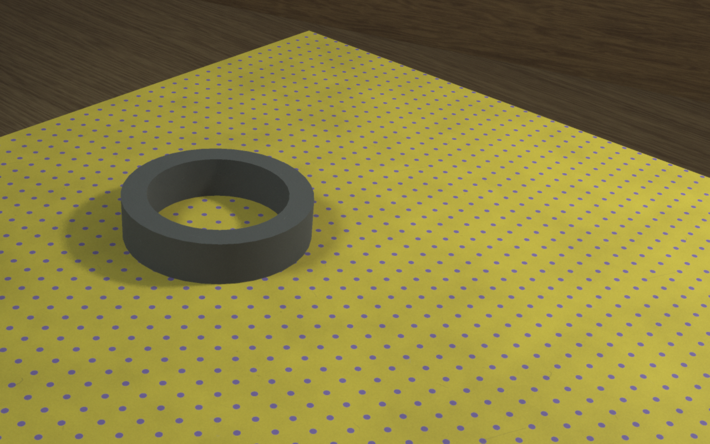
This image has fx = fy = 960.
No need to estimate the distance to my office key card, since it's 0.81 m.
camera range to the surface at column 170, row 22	3.041 m
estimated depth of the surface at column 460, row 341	0.462 m
